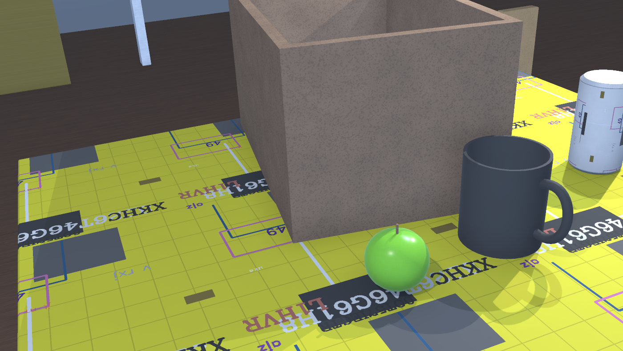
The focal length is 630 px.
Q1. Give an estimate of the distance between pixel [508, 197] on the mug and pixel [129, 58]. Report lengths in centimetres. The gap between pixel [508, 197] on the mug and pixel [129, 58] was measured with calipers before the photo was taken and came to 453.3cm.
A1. 453.3cm

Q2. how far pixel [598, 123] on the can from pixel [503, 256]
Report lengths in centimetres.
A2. It comes to 29.4cm.

